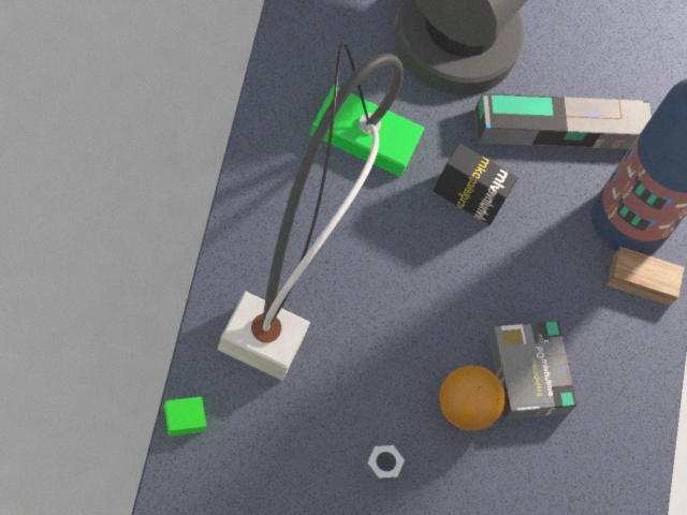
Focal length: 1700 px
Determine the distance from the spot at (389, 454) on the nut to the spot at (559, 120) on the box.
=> approximately 1.4 feet
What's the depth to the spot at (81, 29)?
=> approximately 9 feet
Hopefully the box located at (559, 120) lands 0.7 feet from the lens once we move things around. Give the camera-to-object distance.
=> approximately 6 feet
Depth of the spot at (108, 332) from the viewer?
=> approximately 8.3 feet
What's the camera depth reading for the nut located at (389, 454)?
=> approximately 5.5 feet
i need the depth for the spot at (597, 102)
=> approximately 6.1 feet
